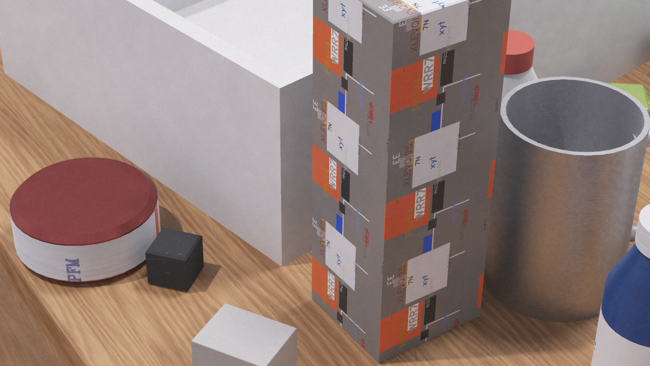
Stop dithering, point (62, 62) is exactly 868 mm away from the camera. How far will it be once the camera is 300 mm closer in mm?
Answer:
568
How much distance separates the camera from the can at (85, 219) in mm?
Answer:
740
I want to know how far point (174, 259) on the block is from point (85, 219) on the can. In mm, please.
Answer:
57
